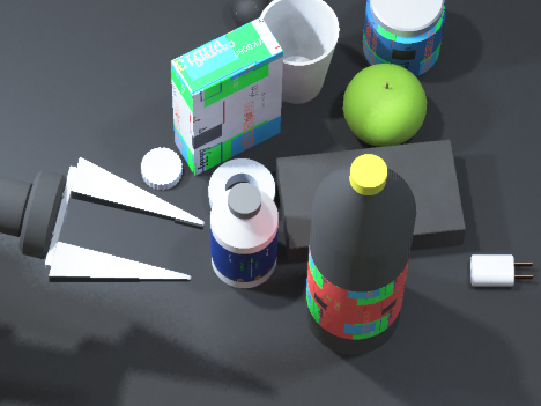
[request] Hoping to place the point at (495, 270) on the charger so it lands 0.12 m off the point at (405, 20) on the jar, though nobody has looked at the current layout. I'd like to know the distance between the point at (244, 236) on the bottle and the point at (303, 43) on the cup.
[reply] Roughly 0.26 m
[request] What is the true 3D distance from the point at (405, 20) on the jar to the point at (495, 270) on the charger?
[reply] Roughly 0.25 m
